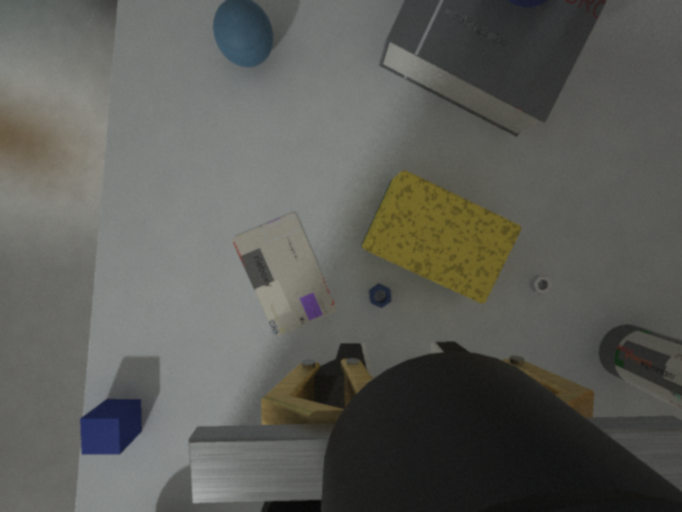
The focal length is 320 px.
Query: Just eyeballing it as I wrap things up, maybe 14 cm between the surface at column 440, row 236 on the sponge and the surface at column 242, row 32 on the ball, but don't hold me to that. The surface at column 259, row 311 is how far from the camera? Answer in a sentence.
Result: The range from the camera to the surface at column 259, row 311 is 25.7 cm.
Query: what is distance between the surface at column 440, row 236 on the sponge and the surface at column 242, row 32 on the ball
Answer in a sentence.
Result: A straight line from the surface at column 440, row 236 on the sponge to the surface at column 242, row 32 on the ball would be 18.4 cm long.
